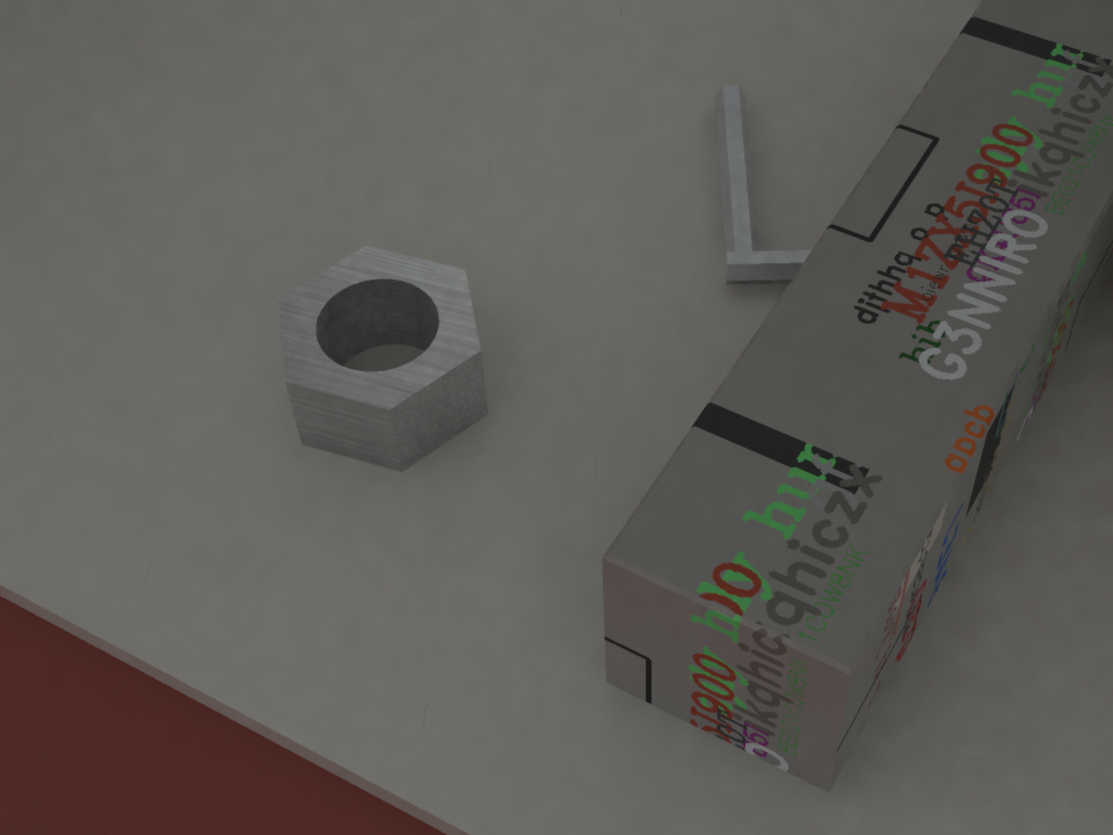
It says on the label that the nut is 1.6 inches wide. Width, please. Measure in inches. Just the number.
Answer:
1.6
